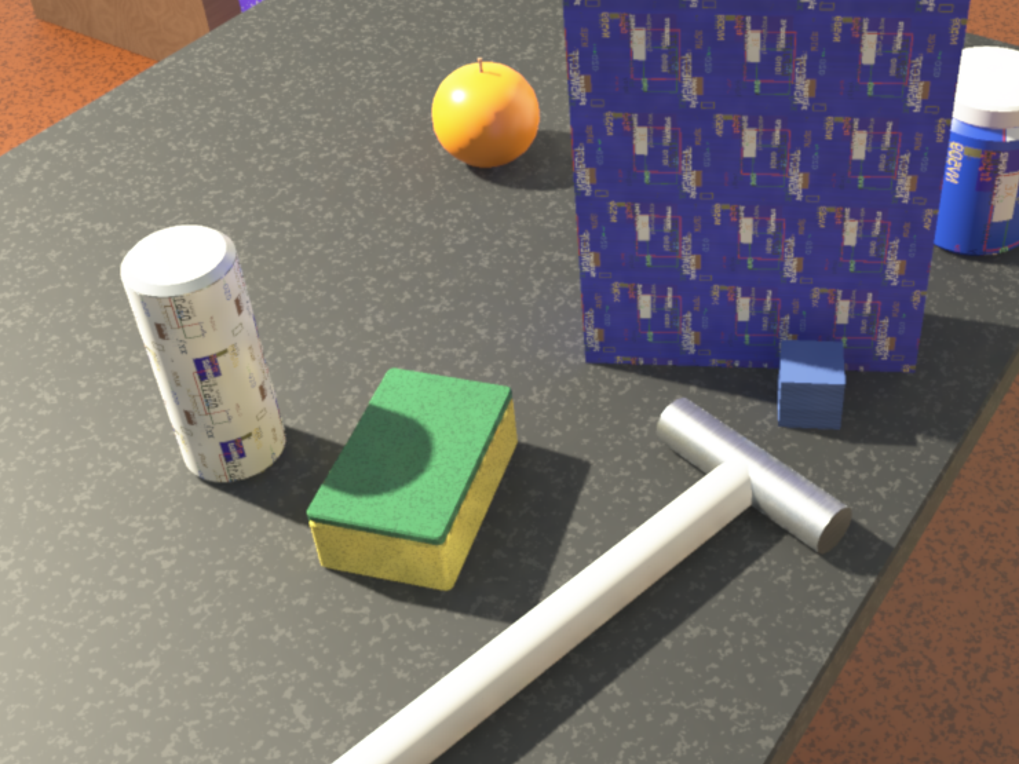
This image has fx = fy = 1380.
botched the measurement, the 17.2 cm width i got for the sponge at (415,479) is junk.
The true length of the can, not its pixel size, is 13.7 cm.
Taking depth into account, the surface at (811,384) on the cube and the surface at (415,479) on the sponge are 21.1 cm apart.
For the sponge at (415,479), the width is 7.7 cm.
